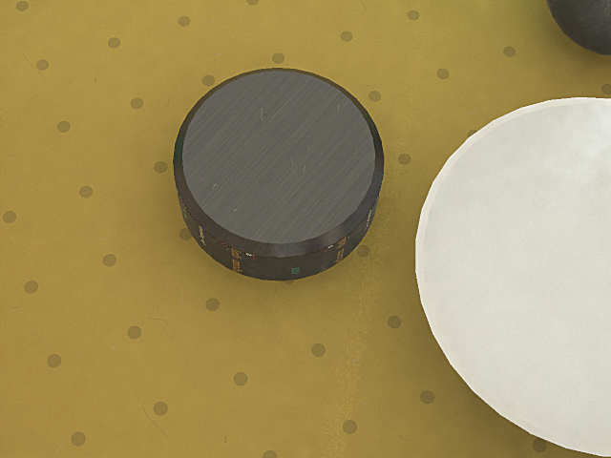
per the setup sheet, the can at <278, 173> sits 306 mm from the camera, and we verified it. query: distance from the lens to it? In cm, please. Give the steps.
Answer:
Distance: about 30.6 cm (given)
So the depth is 30.6 cm.
